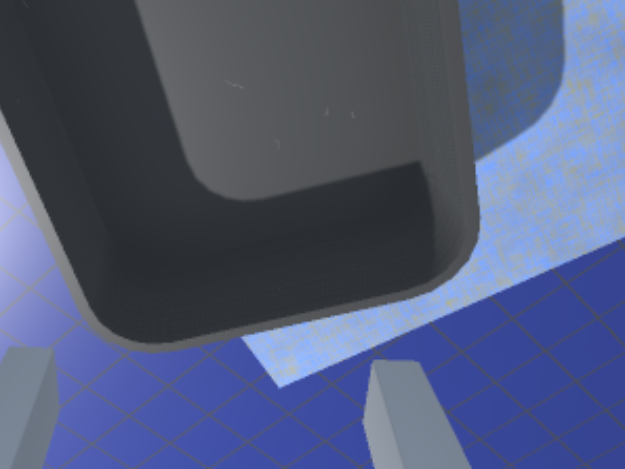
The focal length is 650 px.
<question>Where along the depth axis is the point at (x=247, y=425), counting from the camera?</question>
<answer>40.8 cm</answer>
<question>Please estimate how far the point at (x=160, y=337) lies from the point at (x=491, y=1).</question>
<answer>20.3 cm</answer>
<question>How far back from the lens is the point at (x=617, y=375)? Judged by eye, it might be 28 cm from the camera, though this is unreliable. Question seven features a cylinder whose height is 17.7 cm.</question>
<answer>42.6 cm</answer>
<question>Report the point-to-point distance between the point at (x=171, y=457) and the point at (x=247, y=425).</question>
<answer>5.3 cm</answer>
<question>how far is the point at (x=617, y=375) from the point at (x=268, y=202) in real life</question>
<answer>24.1 cm</answer>
